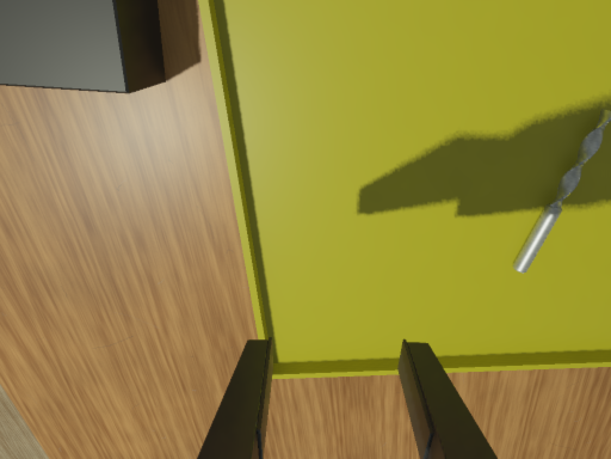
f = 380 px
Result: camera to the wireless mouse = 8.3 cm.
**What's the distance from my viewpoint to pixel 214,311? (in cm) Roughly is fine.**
approximately 23 cm

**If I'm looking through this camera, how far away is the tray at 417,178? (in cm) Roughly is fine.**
approximately 19 cm

